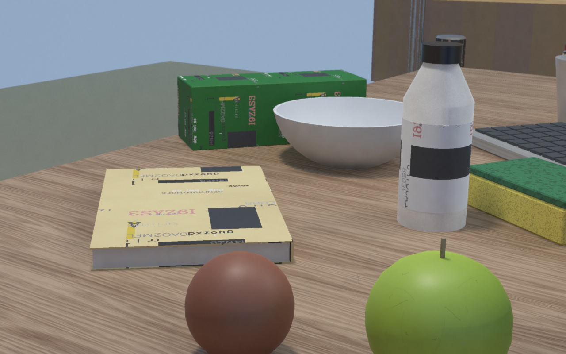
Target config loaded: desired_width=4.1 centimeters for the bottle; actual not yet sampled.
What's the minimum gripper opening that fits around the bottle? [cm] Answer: 5.2 centimeters.
